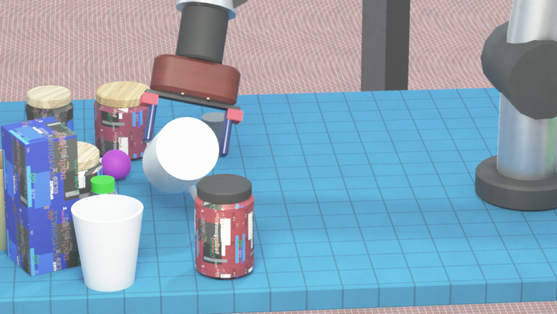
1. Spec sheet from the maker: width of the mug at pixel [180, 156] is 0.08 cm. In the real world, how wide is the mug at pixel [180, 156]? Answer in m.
Roughly 0.08 m. The 0.08 cm figure must have the wrong number or unit.
